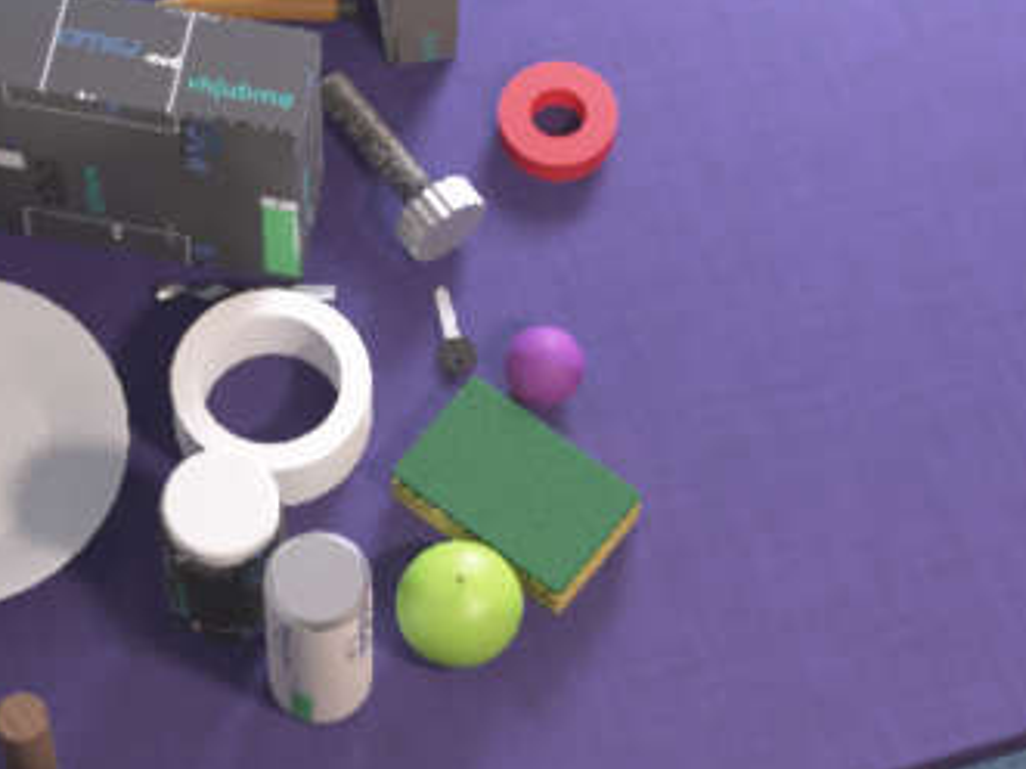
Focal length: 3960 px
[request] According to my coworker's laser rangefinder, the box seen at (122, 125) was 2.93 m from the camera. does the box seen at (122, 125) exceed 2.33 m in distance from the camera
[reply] Yes
